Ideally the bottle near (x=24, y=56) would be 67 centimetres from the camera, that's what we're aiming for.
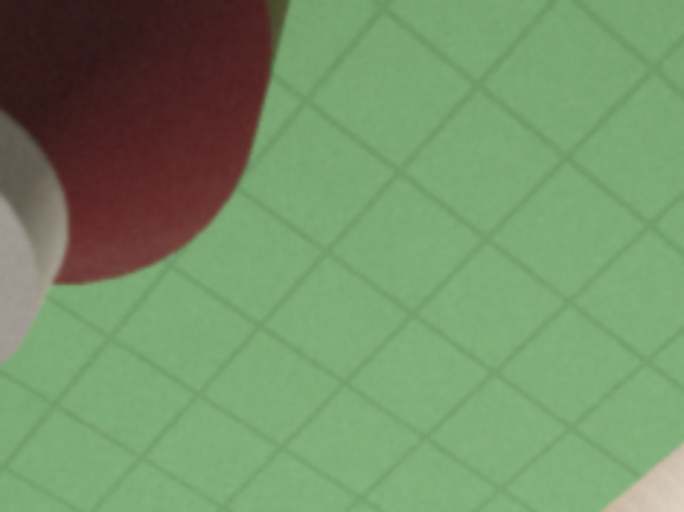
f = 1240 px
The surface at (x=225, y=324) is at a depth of 33 centimetres.
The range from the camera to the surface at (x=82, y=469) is 36 centimetres.
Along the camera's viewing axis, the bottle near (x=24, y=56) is 14 centimetres out.
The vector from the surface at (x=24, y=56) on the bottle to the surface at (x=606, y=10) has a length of 18 centimetres.
